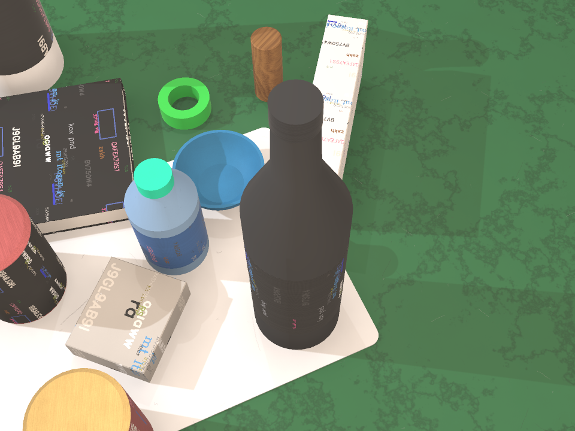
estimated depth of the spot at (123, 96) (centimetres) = 77
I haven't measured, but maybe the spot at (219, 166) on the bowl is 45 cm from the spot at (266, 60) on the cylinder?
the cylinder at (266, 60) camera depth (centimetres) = 70
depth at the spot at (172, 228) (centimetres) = 59
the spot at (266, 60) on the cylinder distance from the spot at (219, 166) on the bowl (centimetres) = 11
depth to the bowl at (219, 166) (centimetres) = 72
